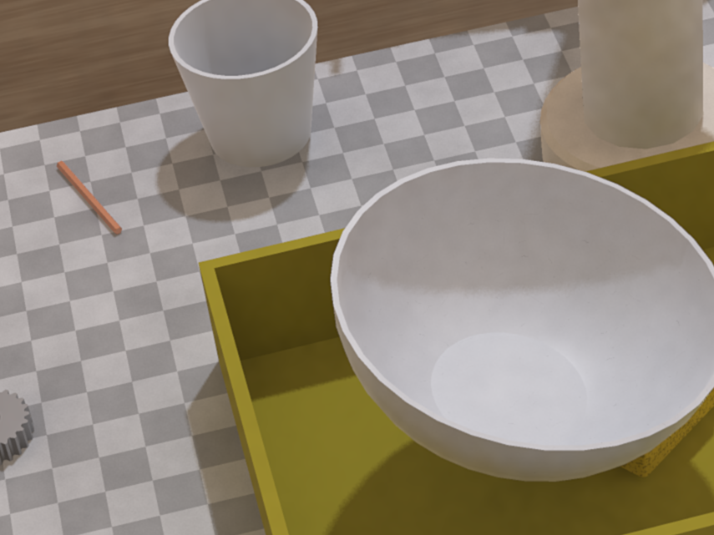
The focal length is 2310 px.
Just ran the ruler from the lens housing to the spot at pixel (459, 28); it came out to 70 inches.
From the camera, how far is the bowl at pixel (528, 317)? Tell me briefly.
47.2 inches.
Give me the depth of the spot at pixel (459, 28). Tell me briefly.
I'll go with the given 70 inches.
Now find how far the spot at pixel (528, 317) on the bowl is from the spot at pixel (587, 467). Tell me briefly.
It comes to 5.8 inches.
